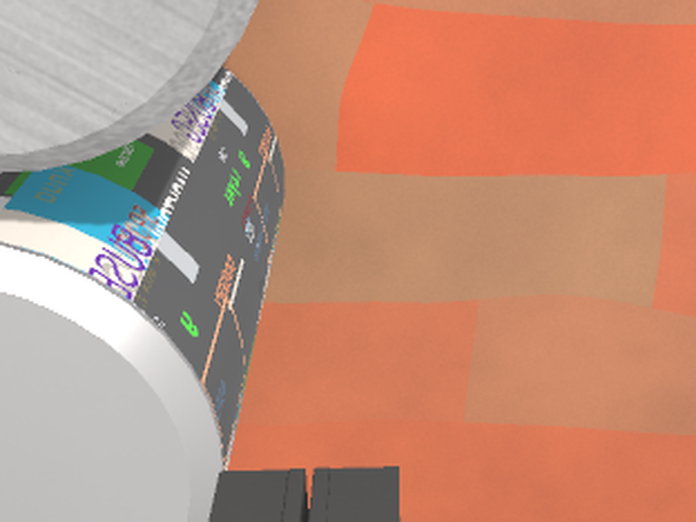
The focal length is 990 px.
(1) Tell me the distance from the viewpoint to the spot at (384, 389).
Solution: Around 27.5 centimeters
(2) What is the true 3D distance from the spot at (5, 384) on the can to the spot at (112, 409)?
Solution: Around 1.5 centimeters
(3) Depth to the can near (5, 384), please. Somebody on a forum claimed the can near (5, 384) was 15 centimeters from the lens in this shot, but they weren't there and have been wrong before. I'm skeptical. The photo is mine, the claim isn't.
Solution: Around 14.2 centimeters
